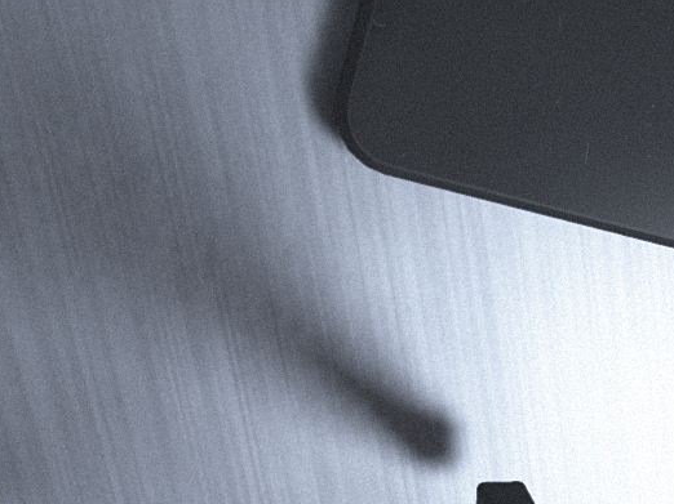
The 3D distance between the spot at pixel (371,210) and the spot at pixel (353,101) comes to 2.1cm.
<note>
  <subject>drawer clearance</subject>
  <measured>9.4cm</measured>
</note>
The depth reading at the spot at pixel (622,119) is 14.1cm.
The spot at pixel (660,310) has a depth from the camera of 15.8cm.
